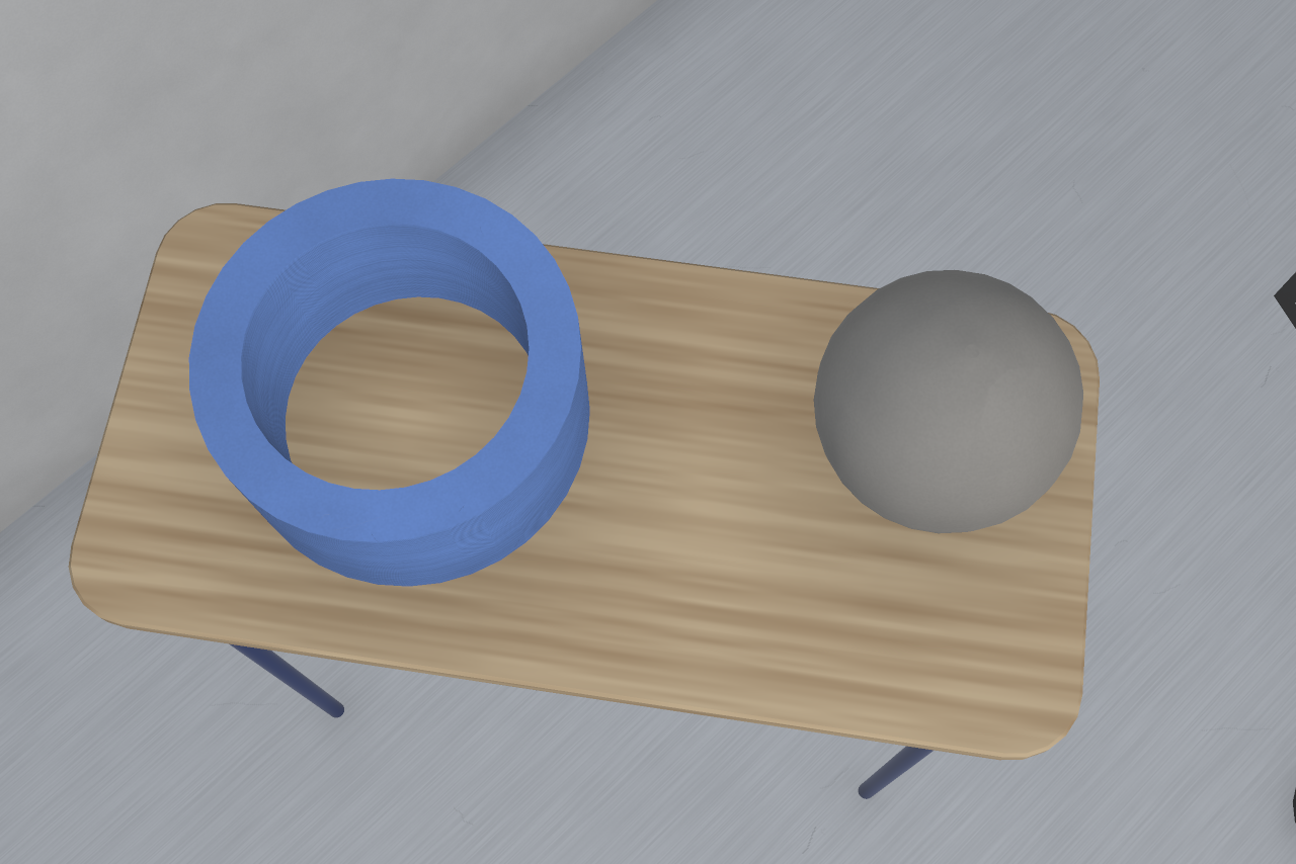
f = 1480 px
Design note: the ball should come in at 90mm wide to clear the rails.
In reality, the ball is 68mm wide.
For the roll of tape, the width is 103mm.
